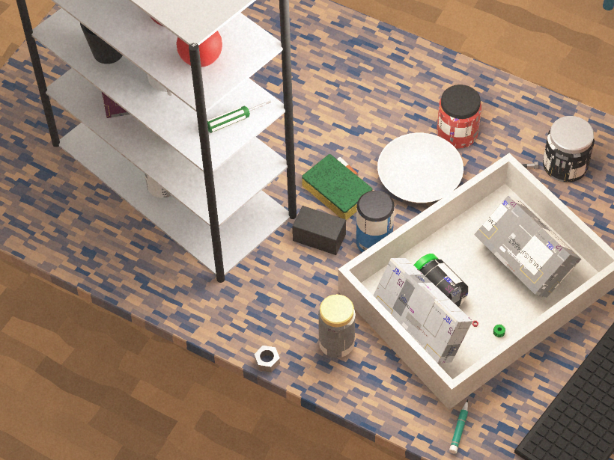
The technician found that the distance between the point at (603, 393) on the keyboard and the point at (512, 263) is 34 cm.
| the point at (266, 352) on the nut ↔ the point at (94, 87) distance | 71 cm |
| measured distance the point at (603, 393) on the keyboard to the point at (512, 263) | 34 cm |
